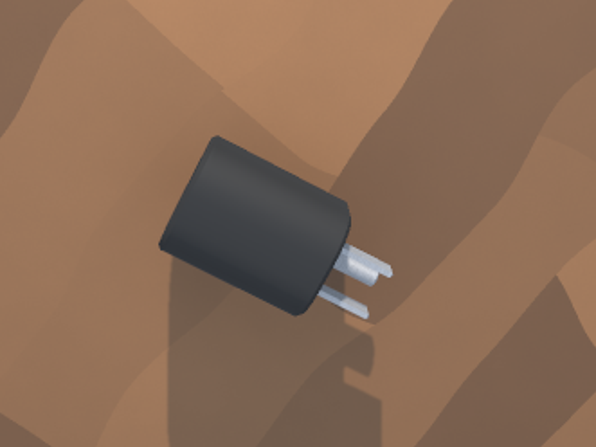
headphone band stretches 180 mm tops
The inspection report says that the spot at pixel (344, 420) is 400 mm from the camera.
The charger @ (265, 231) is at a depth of 329 mm.
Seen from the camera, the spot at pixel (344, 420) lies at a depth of 400 mm.
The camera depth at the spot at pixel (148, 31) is 358 mm.
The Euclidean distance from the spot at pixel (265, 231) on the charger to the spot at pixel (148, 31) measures 90 mm.
